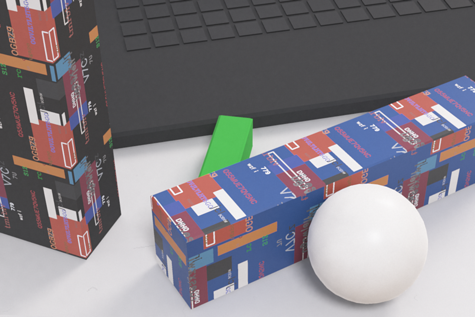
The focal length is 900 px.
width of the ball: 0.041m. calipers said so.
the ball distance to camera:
0.299m
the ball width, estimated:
0.041m
